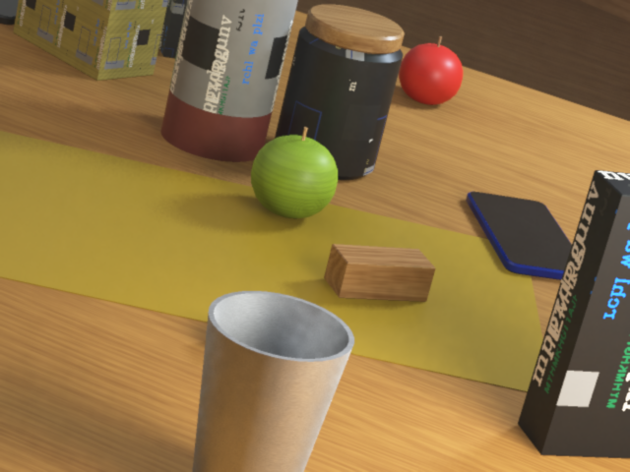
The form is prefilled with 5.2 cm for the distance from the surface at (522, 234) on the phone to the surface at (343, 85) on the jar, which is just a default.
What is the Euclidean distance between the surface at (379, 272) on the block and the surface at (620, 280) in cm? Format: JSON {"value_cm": 23.9}
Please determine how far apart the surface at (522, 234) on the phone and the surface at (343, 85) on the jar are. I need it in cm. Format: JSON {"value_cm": 18.9}
